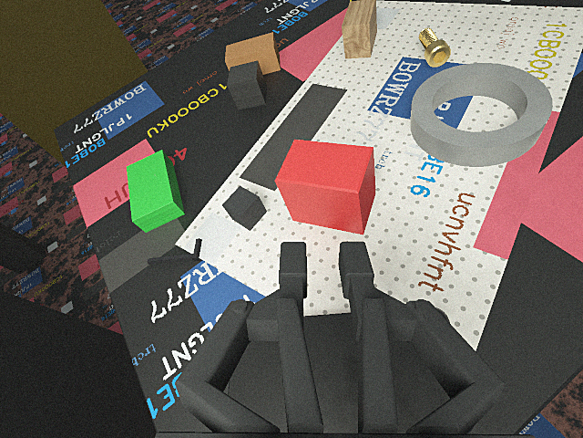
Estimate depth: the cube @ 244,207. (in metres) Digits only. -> 0.293
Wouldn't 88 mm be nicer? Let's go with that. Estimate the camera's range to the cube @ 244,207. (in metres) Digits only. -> 0.293
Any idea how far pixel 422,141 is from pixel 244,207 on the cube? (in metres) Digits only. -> 0.175
